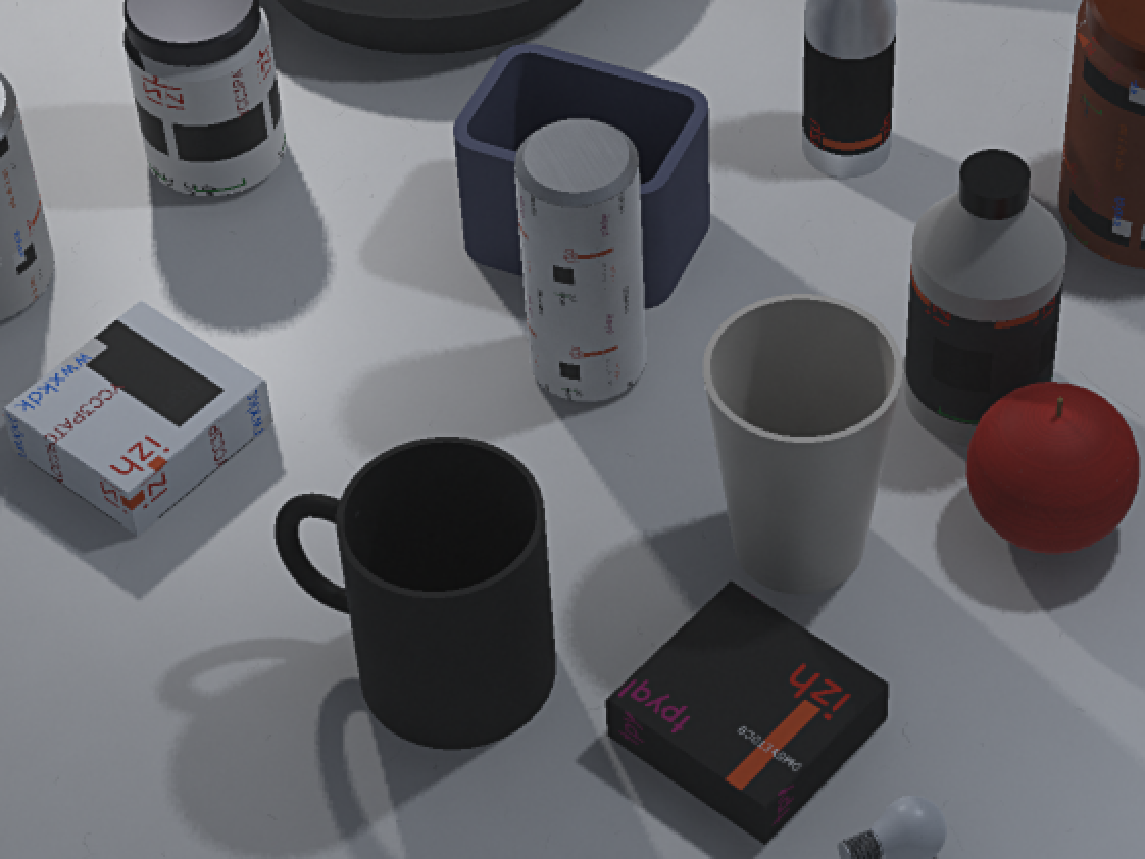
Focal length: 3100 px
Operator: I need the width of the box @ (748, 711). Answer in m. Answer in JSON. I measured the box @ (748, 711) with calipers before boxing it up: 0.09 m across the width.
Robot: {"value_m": 0.09}
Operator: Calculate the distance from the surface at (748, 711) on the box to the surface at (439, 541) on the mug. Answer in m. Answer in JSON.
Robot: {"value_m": 0.15}
